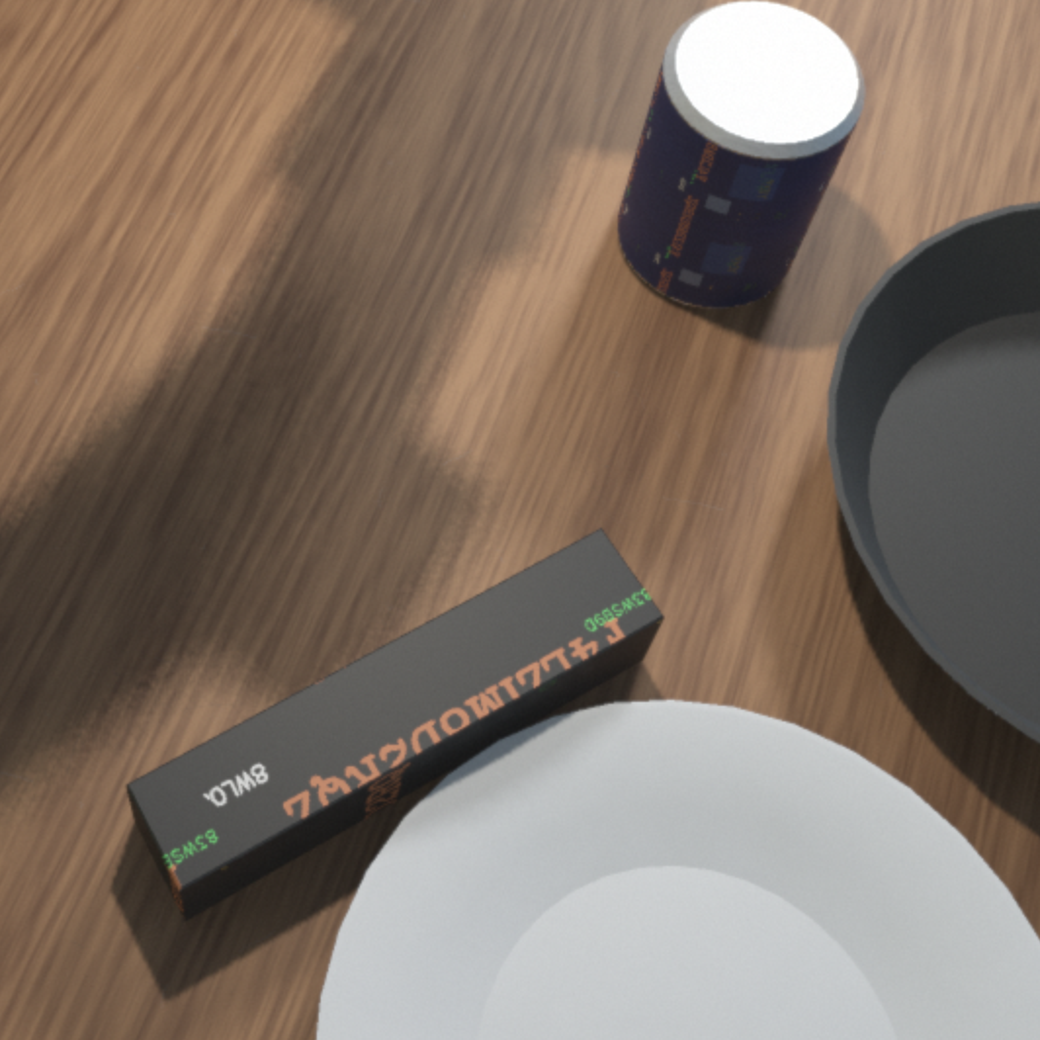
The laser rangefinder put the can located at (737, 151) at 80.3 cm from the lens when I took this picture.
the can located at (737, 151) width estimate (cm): 9.2
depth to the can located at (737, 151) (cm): 80.3
